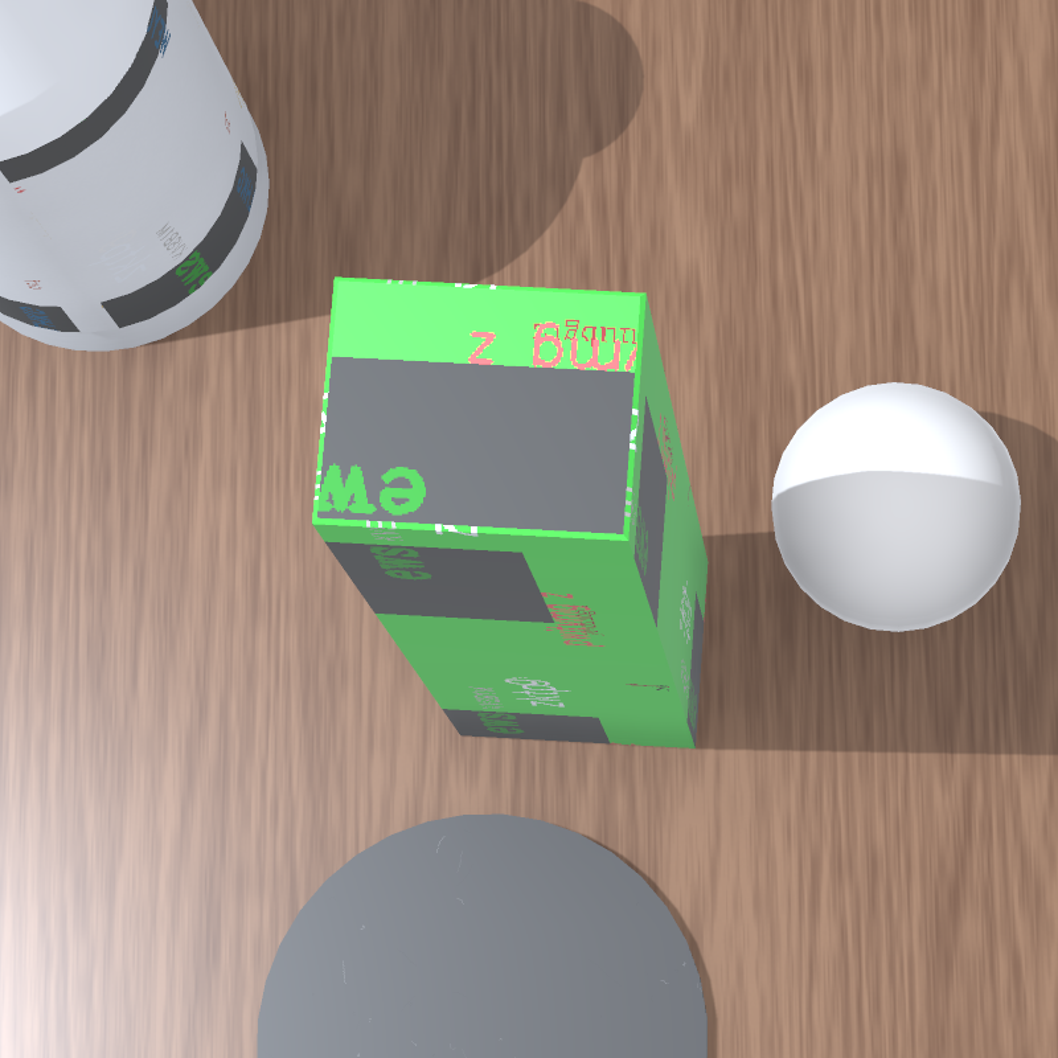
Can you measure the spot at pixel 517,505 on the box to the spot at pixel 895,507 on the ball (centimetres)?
16.4 cm

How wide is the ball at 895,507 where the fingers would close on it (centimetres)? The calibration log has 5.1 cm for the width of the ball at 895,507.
5.1 cm

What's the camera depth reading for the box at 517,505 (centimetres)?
58.2 cm

